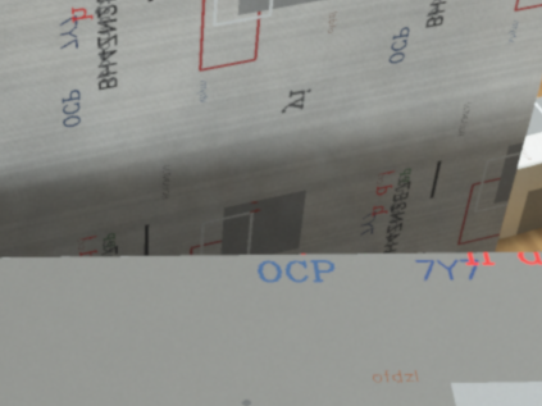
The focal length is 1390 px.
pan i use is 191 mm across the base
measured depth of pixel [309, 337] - 294 mm
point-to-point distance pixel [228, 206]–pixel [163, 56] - 60 mm
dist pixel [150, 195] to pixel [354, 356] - 99 mm
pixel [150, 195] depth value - 370 mm
